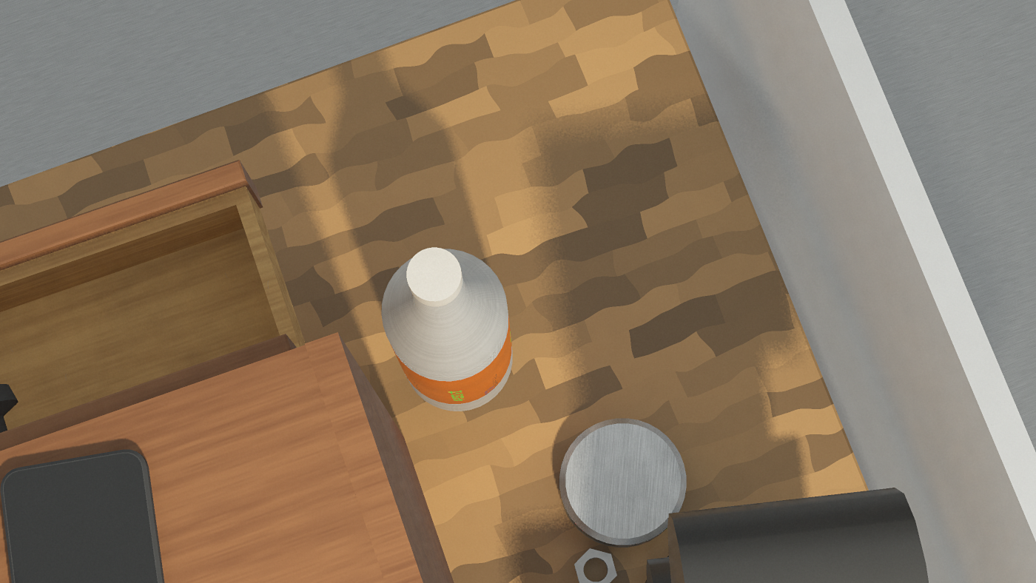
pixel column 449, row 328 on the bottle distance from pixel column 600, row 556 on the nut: 10.4 inches
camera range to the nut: 53.6 inches
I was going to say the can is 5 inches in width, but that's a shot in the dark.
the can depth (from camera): 53.1 inches
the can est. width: 3.3 inches
